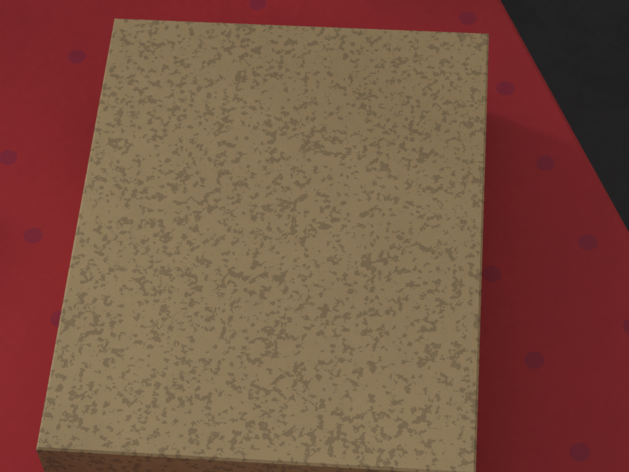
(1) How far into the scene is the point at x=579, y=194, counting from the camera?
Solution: 68.5 centimetres.
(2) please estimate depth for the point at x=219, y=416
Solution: 58.1 centimetres.
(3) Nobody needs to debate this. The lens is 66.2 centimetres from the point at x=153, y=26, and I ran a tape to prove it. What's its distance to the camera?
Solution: 66.2 centimetres.
